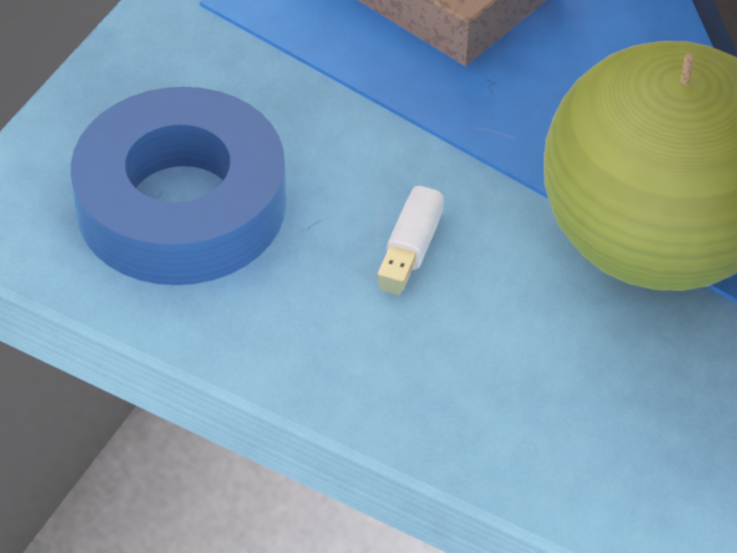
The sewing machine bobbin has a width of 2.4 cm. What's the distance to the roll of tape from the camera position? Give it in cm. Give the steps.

Physical size ≈ 6.4 cm
Edges: (72, 191), (285, 181)
Apparent size = √((285 − 72)² + (191 − 181)²) = 213 px
Focal length ≈ 2080 px
Depth = focal length × physical size / apparent size = 2080 × 6.4 / 213 = 62.5 cm
